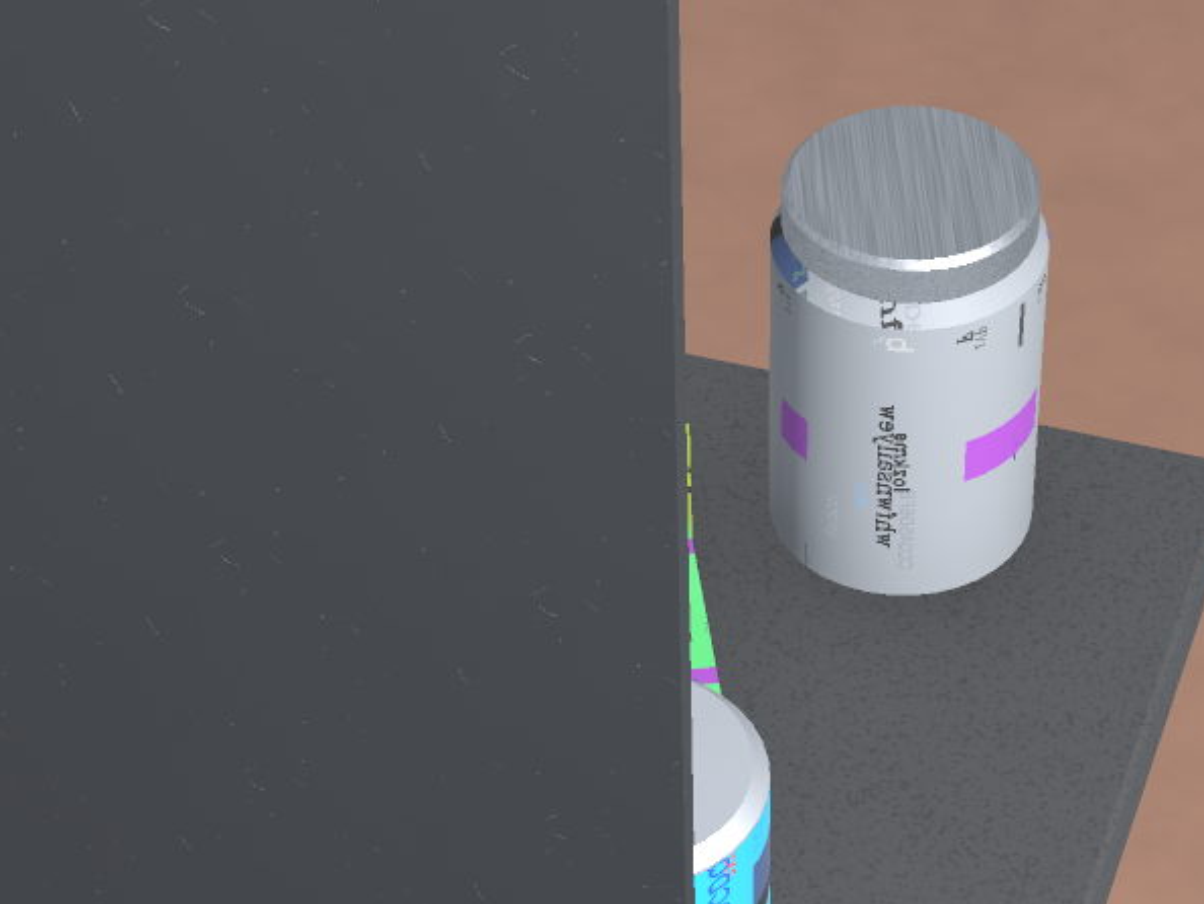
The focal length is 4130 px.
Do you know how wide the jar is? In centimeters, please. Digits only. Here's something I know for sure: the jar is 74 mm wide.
7.4
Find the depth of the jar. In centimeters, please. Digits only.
110.7
